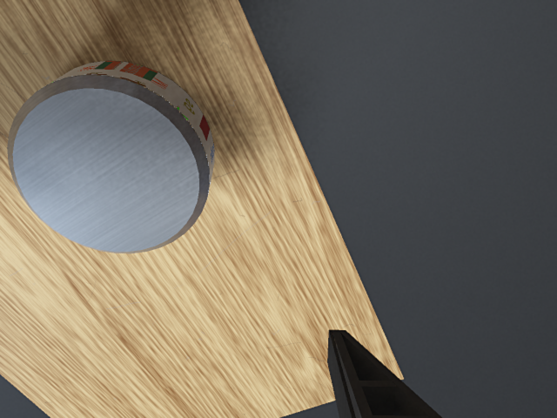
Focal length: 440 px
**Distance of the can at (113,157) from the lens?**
18.1 cm.

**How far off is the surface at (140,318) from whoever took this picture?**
27.4 cm.

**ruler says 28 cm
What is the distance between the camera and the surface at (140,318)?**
28 cm.

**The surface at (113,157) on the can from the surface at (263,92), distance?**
7.6 cm.

